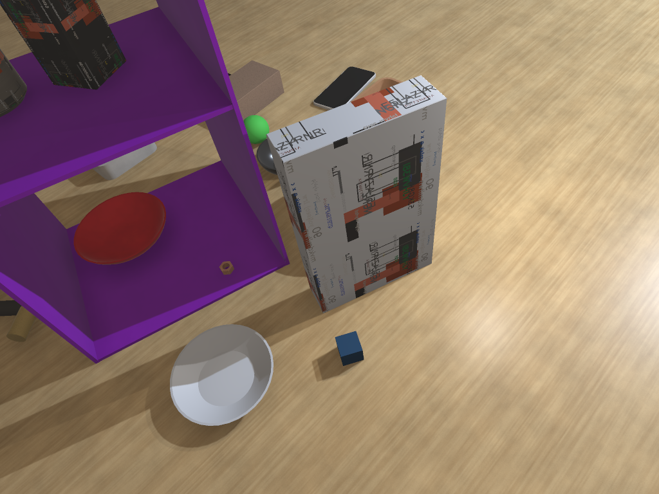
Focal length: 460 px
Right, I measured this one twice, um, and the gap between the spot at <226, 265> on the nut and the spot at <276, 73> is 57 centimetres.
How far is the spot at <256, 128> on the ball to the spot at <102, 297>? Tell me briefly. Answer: Straight line: 49.4 centimetres.
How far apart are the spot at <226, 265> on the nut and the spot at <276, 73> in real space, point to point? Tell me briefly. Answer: I get 57 centimetres.
